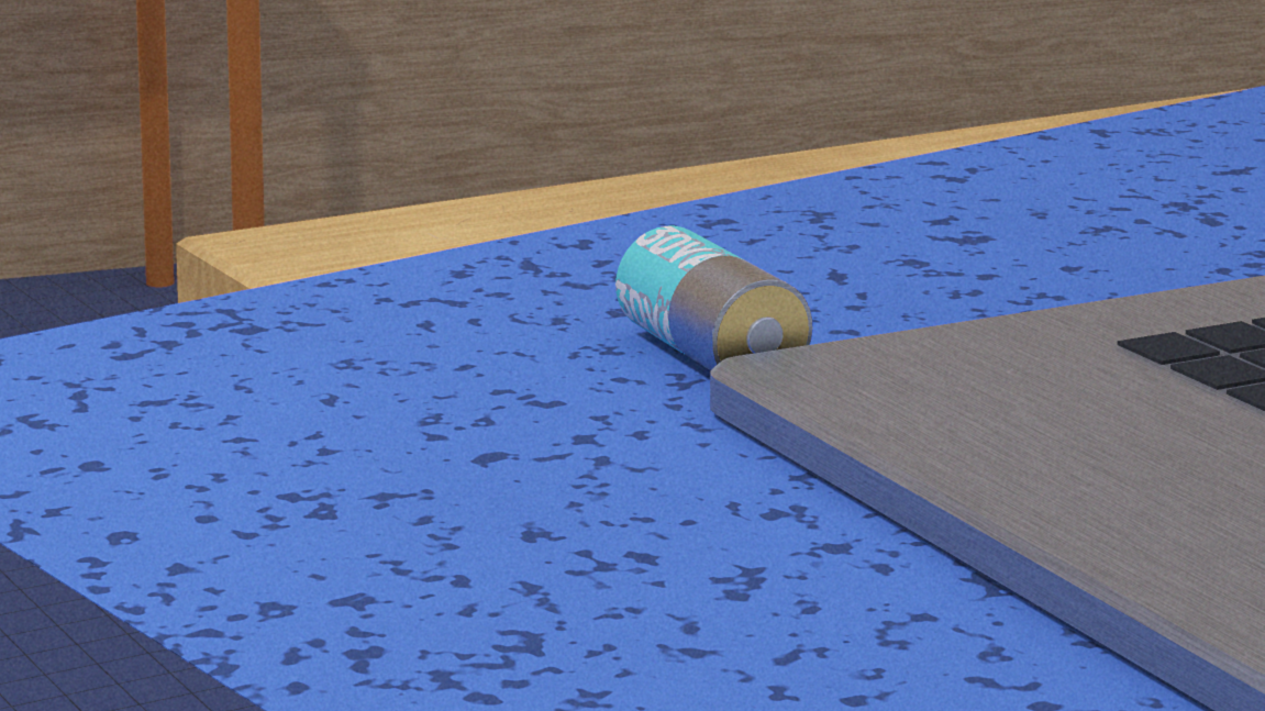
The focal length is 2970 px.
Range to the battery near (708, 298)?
67 cm
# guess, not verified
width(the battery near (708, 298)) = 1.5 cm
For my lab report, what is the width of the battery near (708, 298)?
2.6 cm
